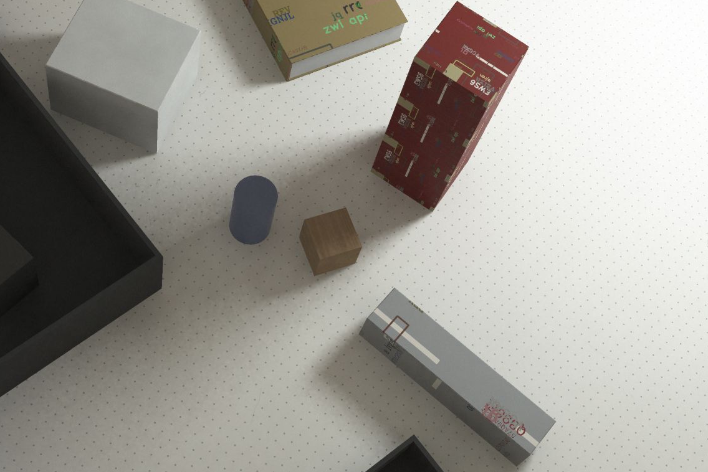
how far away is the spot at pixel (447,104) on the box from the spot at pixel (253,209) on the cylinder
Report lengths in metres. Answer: About 0.194 m.
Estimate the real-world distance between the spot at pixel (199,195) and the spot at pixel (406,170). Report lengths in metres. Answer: About 0.194 m.
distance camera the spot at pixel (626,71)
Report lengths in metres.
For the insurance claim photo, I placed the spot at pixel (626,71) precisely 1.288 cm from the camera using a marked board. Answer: I think there's been a mix-up: it looks like 1.288 m, not 1.288 cm.
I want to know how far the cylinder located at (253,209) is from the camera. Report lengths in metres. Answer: About 1.086 m.
